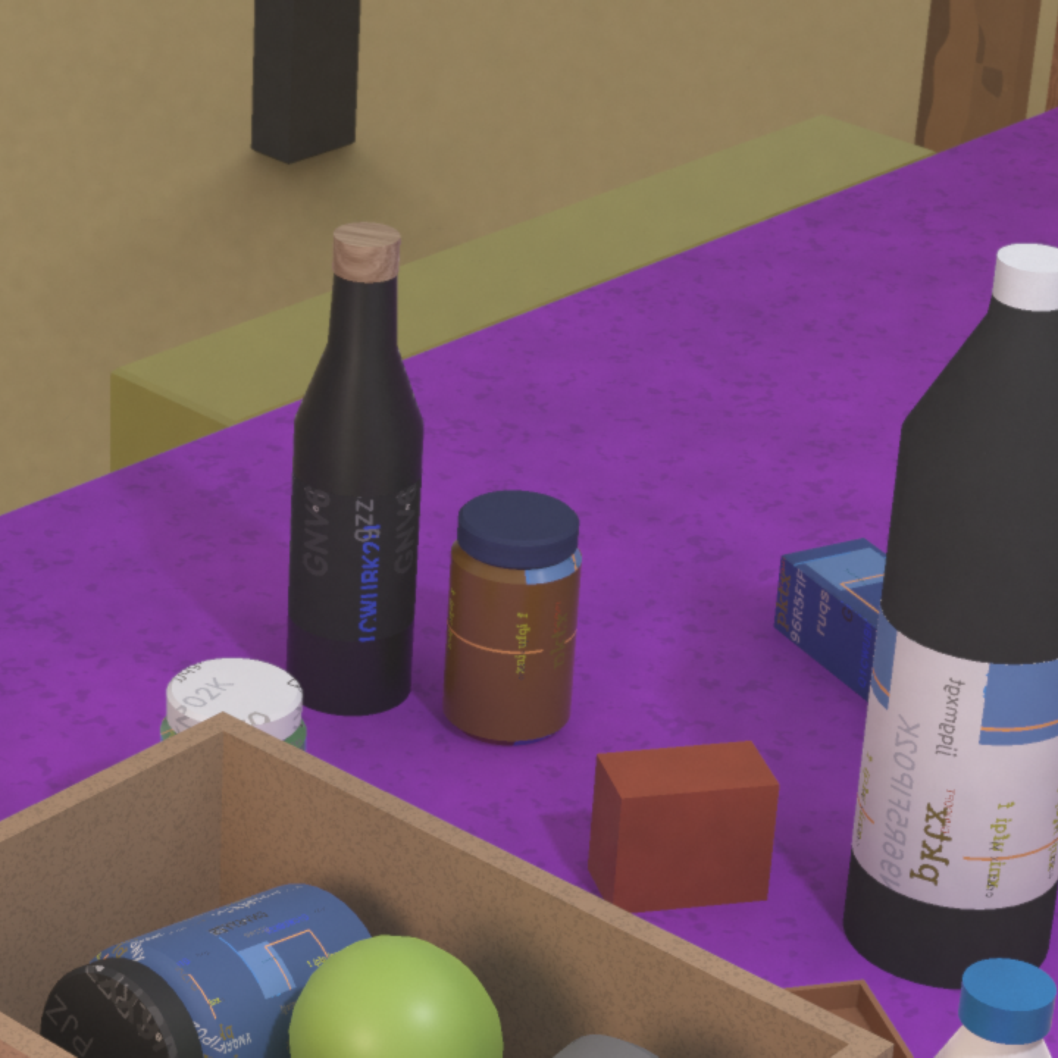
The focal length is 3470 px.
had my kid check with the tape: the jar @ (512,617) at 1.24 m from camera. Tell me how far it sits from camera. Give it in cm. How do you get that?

Depth ≈ 124.0 cm (your figure)
No estimate is needed, so the answer is 124.0 cm.
